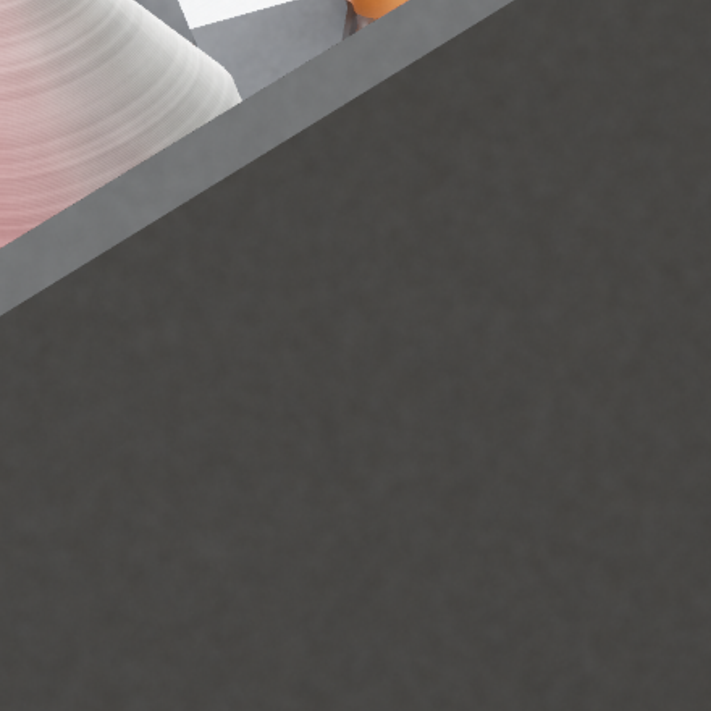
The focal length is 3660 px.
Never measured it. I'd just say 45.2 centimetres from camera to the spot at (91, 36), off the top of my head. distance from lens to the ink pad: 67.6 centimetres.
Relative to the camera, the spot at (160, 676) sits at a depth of 59.8 centimetres.
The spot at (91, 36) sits 100.4 centimetres from the camera.
